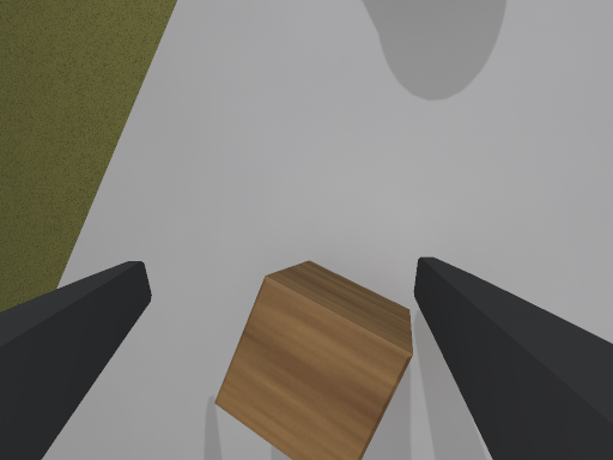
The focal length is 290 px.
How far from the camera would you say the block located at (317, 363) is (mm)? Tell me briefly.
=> The camera is 80 millimeters from the block located at (317, 363).
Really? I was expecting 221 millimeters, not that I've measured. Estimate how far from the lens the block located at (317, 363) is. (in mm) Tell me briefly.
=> Its depth is about 80 millimeters.
